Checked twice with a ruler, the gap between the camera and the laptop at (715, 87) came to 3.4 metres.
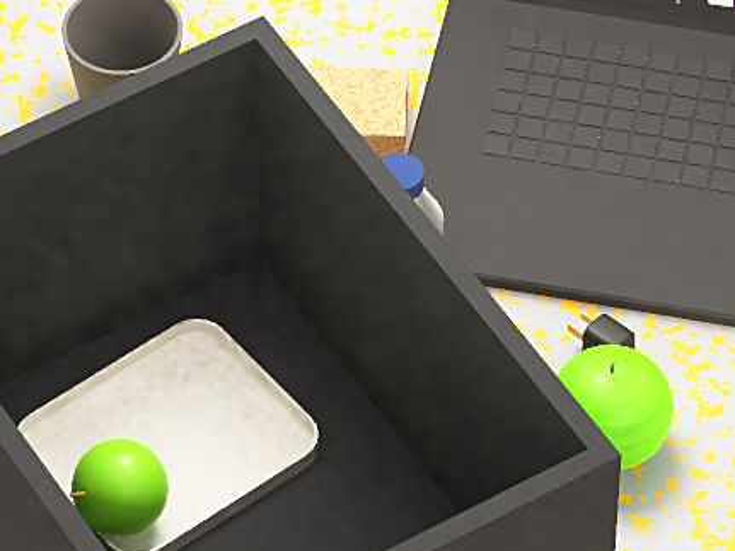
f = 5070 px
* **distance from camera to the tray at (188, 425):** 3.2 metres
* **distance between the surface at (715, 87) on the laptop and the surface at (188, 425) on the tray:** 0.4 metres
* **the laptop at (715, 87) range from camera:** 3.4 metres
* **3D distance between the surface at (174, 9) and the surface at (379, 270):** 0.3 metres
